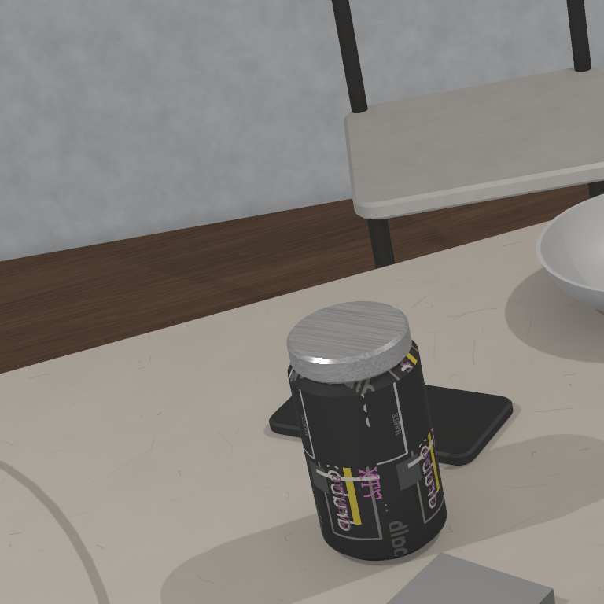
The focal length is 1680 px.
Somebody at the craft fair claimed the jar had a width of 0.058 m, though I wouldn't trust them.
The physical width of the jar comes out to 0.069 m.
